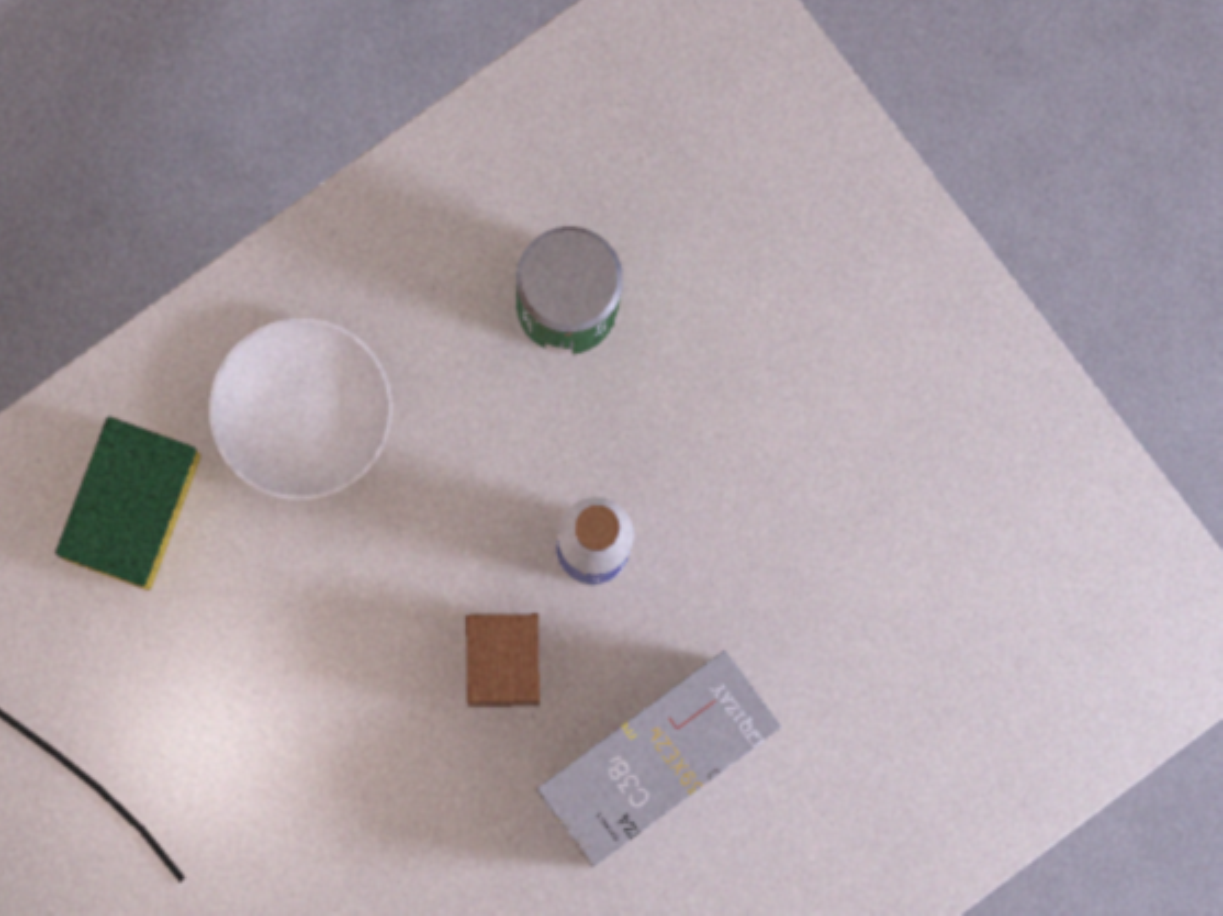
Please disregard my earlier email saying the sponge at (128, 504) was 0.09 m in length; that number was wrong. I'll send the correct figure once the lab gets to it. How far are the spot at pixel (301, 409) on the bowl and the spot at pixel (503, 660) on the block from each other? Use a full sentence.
The 3D distance between the spot at pixel (301, 409) on the bowl and the spot at pixel (503, 660) on the block comes to 0.24 m.
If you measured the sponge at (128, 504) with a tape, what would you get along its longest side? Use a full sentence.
The span of the sponge at (128, 504) along its longest direction is 0.1 m.
